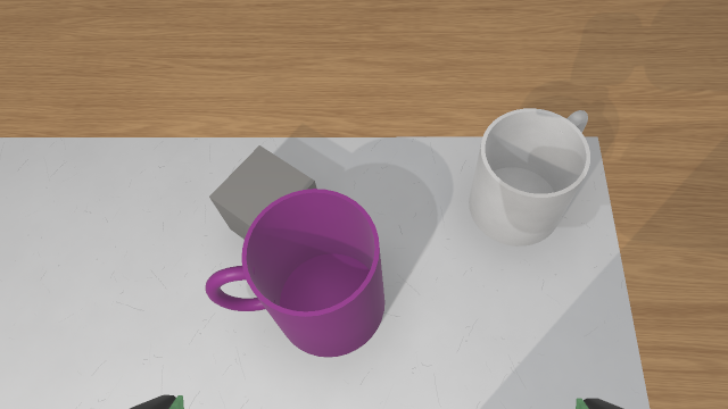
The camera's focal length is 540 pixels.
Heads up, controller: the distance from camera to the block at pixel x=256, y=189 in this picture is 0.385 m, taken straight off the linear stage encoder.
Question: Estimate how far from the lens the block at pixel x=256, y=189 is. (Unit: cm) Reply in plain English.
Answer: The depth is 38.5cm.

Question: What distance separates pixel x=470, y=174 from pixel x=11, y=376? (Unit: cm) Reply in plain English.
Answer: Straight line: 37.2cm.

